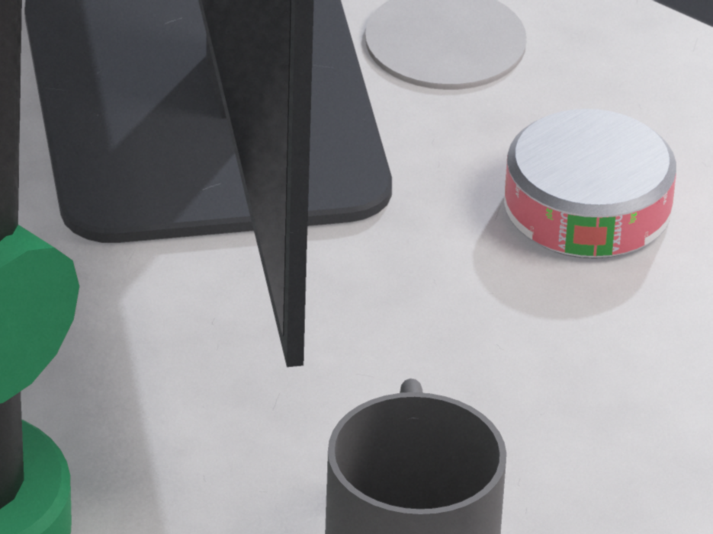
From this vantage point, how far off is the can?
1.89 meters
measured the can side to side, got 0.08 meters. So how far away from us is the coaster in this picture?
1.94 meters
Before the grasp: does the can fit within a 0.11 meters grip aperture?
yes
